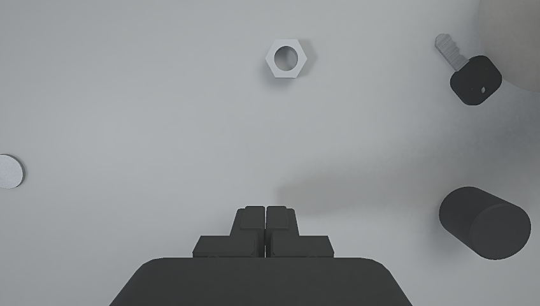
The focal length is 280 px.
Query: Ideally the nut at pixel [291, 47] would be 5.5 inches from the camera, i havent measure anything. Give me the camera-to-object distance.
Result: 5.8 inches
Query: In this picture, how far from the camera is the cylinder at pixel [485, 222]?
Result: 5.8 inches
